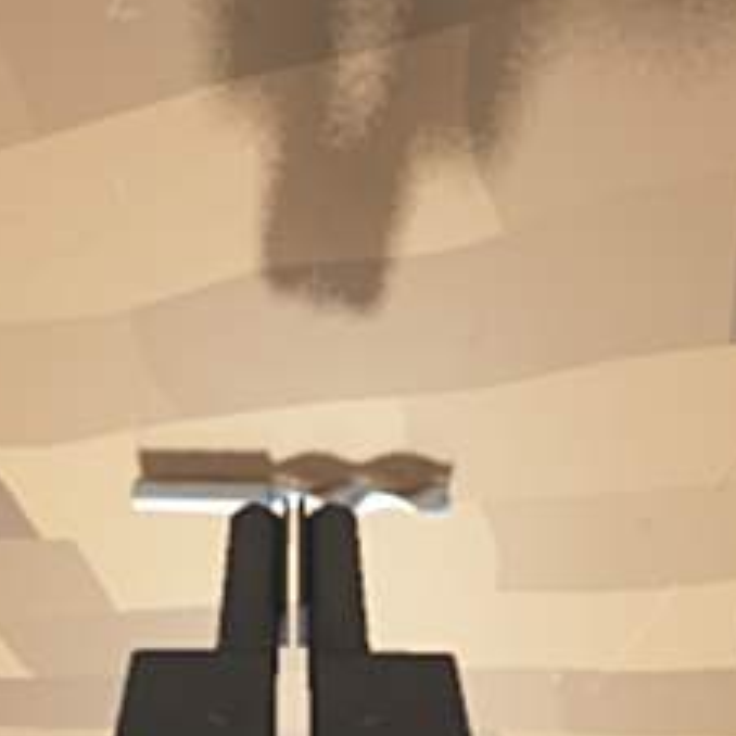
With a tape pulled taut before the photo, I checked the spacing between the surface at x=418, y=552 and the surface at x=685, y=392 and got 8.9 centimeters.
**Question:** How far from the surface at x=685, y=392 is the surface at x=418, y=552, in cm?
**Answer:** 8.9

